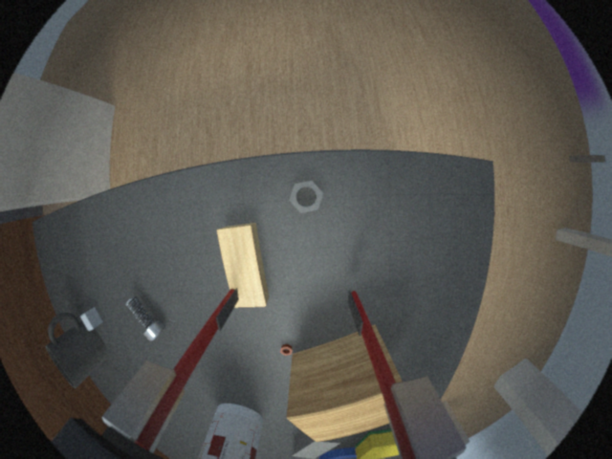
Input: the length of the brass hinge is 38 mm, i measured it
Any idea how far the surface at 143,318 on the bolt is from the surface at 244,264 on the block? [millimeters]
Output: 131
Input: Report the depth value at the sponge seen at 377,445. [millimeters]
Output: 166
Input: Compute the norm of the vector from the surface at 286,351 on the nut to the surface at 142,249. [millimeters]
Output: 161
